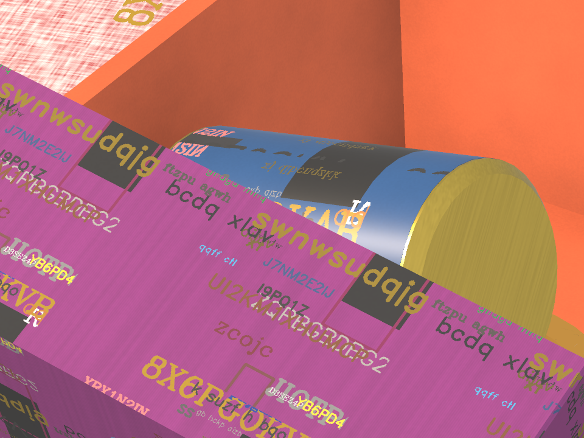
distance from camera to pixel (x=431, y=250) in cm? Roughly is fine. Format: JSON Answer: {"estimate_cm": 87}
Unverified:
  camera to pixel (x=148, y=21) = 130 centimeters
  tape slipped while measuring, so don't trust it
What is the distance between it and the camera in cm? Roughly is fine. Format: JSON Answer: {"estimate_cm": 119}
